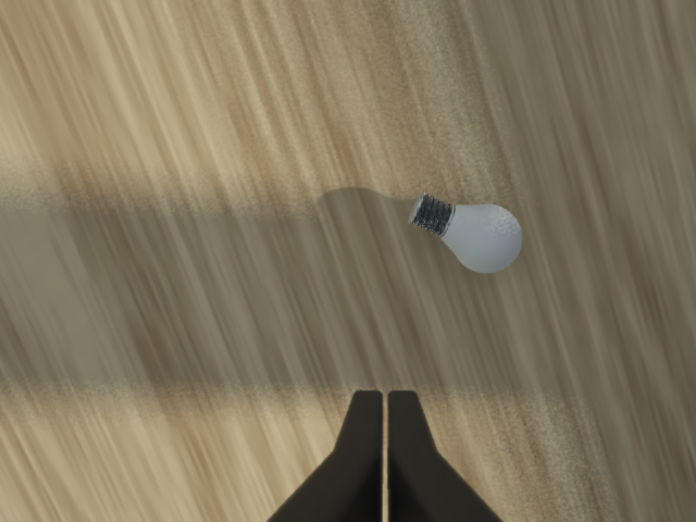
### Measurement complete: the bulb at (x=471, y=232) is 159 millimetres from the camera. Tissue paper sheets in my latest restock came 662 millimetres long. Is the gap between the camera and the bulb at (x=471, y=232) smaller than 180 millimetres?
yes

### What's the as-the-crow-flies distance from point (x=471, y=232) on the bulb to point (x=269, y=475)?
about 119 millimetres

